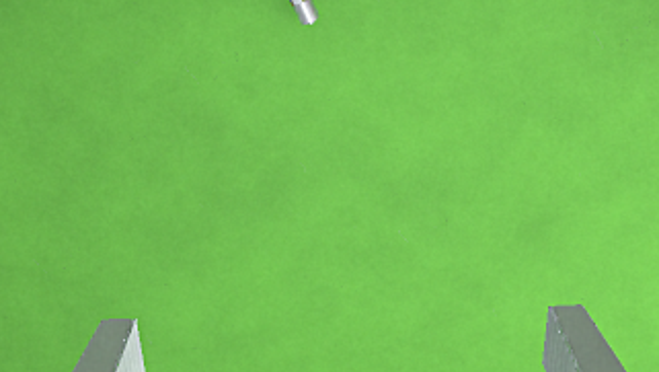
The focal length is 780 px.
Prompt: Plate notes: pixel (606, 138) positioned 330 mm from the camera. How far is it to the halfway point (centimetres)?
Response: 16.5

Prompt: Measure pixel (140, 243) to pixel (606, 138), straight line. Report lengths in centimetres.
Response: 20.7

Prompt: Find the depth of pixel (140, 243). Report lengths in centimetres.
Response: 35

